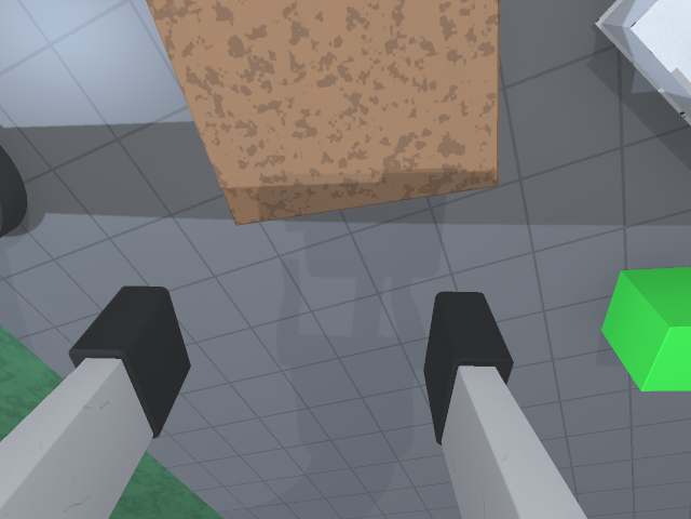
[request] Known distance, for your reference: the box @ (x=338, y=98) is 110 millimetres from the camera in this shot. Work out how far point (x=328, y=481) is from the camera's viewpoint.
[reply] 409 millimetres.
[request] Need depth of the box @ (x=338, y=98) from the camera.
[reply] 110 millimetres.
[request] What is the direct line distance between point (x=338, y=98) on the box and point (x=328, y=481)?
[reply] 406 millimetres.
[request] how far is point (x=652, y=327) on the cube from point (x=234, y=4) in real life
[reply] 248 millimetres.
